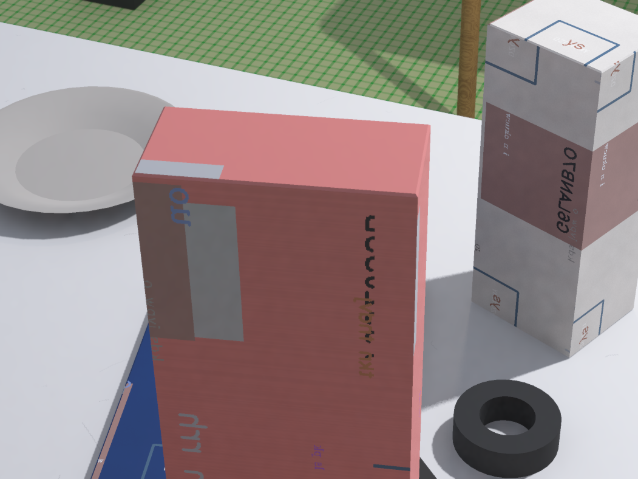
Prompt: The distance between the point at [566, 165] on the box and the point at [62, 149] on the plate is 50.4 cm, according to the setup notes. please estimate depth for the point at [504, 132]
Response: Depth: 100.3 cm.

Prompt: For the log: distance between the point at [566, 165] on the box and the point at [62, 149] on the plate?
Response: I get 50.4 cm.

